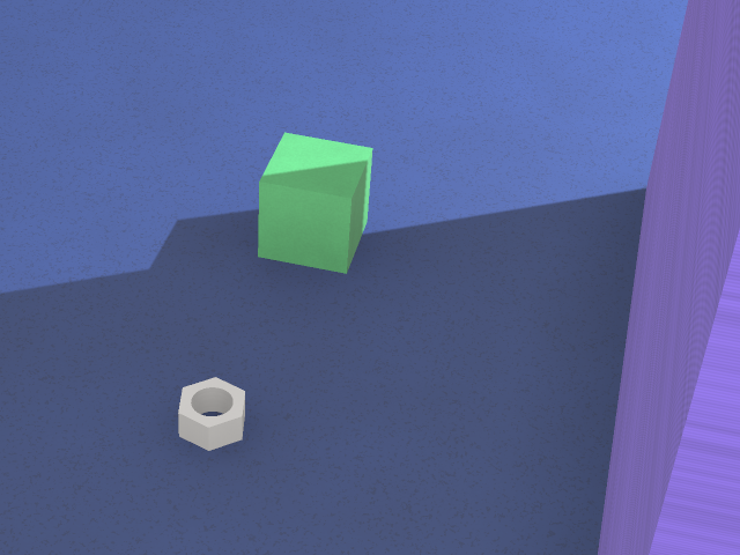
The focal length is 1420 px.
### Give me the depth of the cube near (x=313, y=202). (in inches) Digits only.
19.2

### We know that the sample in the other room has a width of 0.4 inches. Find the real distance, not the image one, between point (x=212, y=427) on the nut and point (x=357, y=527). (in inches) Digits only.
2.1

